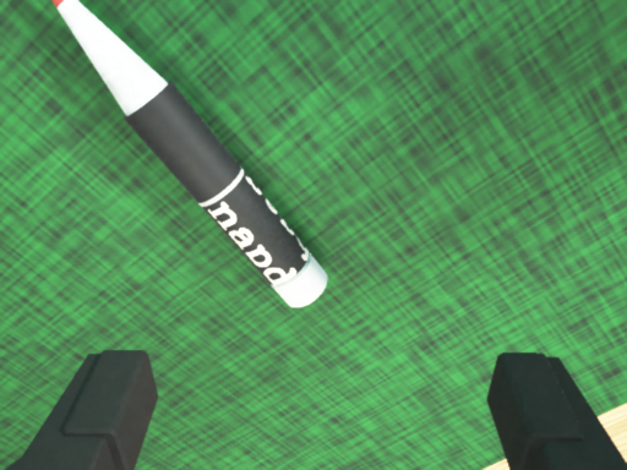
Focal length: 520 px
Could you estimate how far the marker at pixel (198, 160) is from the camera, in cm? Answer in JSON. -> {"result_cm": 15.3}
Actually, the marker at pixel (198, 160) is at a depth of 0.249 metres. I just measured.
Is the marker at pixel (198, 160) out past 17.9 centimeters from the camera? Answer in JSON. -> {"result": true}
